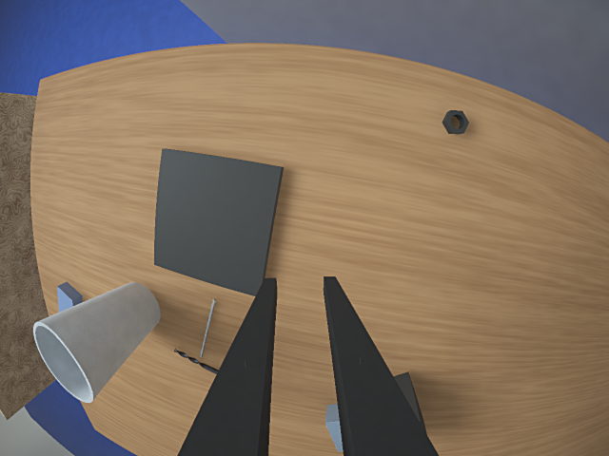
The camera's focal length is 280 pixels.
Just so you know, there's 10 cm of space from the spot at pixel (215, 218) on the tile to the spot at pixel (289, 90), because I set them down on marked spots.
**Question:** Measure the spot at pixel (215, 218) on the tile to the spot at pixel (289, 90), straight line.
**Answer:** 10 cm

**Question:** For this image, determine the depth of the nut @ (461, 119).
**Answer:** 15.2 cm

